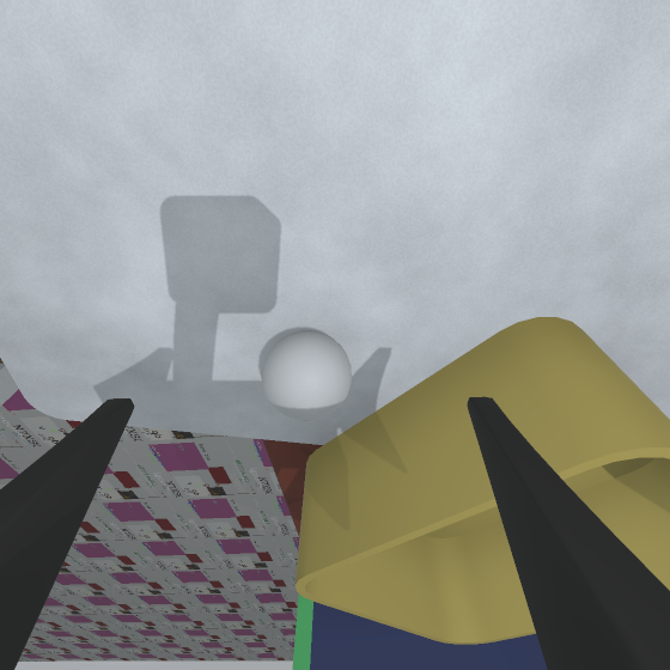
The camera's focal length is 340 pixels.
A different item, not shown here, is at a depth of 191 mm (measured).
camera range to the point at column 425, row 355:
170 mm
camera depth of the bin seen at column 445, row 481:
136 mm
